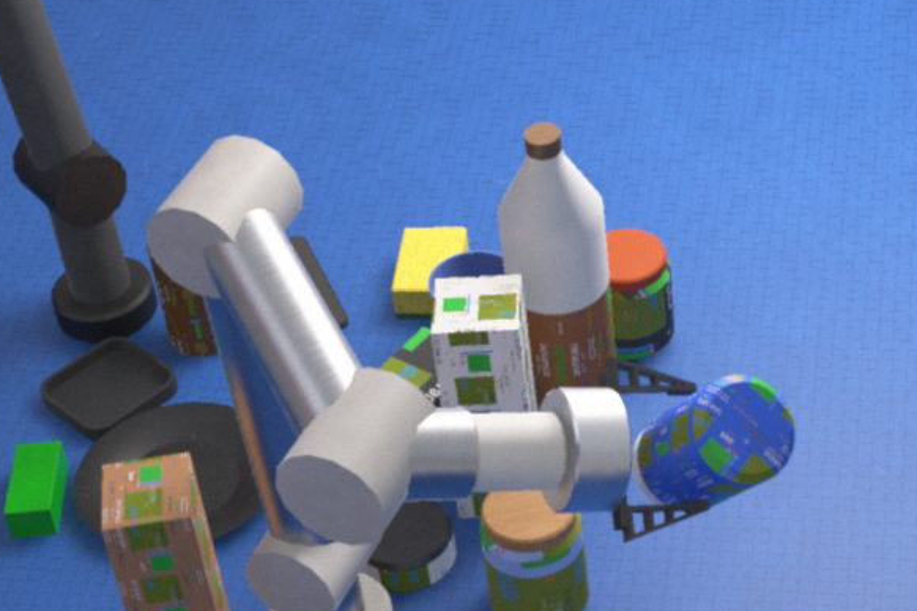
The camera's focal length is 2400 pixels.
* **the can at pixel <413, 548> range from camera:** 199 centimetres
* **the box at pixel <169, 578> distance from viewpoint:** 183 centimetres
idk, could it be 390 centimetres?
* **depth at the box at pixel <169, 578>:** 183 centimetres
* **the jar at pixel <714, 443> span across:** 7 centimetres
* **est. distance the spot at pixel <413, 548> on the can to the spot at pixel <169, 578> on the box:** 23 centimetres
